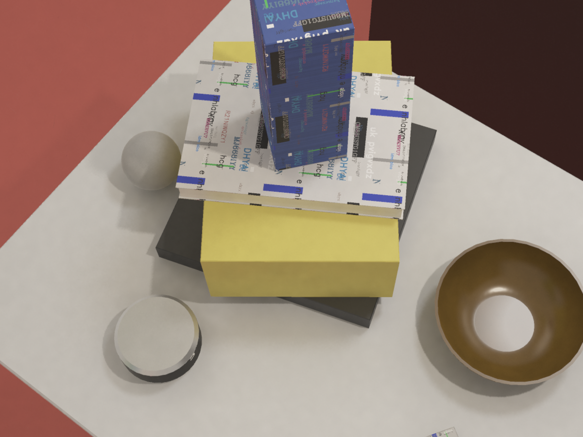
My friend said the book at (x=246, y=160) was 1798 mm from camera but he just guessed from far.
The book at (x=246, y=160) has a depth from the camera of 867 mm.
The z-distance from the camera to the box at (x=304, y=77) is 730 mm.
